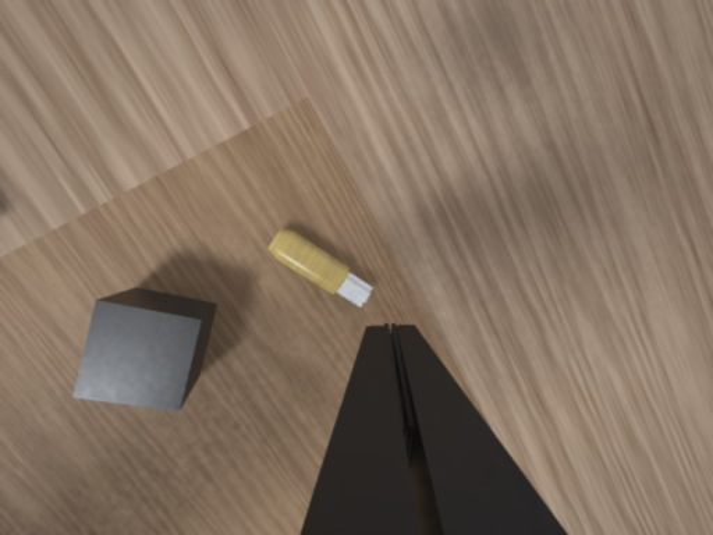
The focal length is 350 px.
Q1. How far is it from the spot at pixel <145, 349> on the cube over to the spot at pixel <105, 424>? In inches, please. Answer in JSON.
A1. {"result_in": 2.6}

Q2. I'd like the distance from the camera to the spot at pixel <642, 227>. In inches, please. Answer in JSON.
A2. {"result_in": 8.8}

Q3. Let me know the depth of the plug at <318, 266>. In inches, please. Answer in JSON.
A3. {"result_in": 6.6}

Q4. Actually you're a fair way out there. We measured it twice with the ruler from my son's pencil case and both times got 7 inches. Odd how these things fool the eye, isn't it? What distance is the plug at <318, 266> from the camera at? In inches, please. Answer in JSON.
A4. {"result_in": 7}

